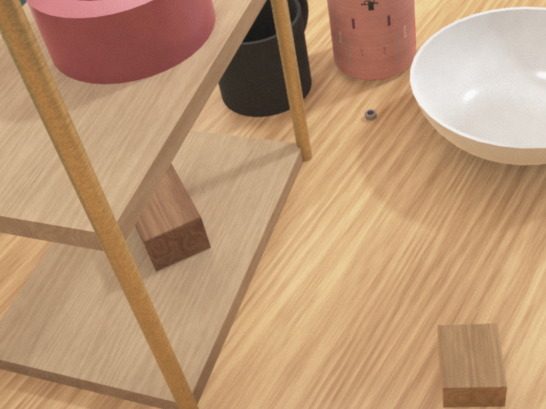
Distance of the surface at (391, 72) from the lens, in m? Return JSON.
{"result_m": 0.738}
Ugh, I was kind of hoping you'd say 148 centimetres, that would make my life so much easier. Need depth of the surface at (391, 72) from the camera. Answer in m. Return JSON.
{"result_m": 0.738}
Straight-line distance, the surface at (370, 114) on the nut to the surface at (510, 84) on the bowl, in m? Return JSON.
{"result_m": 0.126}
